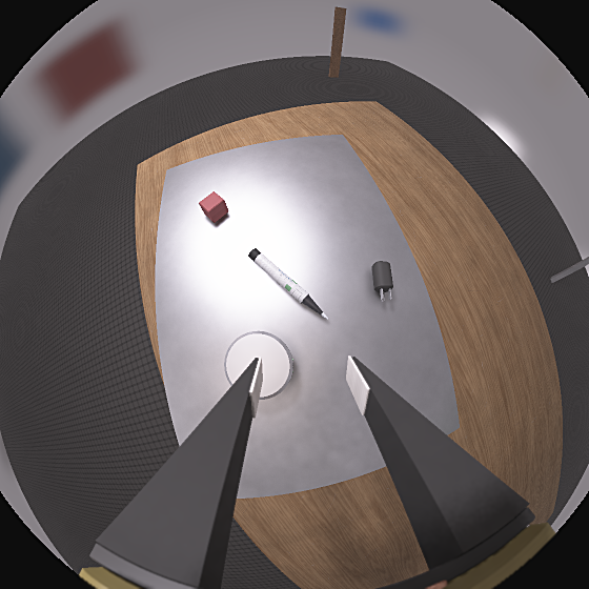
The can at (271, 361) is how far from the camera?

around 250 millimeters

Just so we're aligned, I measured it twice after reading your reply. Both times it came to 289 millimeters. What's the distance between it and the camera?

289 millimeters

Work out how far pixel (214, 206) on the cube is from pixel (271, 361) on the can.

around 291 millimeters

